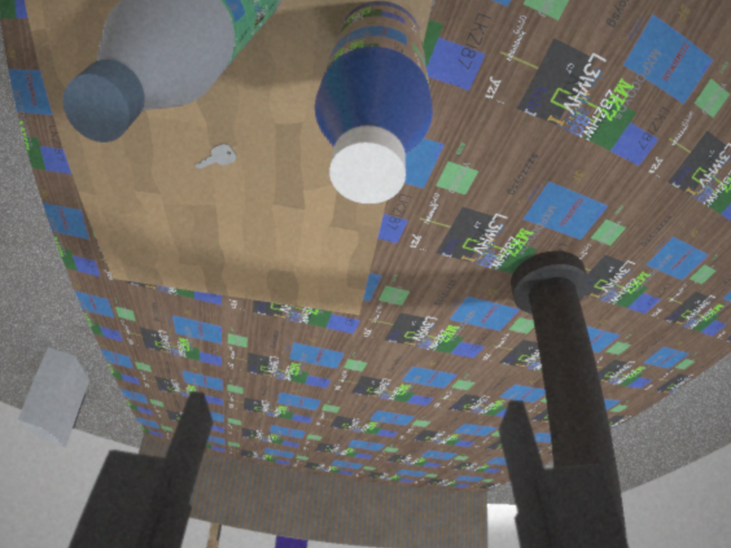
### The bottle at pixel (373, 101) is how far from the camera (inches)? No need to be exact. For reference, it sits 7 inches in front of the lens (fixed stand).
7 inches.

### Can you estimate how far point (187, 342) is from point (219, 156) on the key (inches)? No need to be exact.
15 inches.

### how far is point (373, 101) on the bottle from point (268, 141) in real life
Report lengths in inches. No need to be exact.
8 inches.

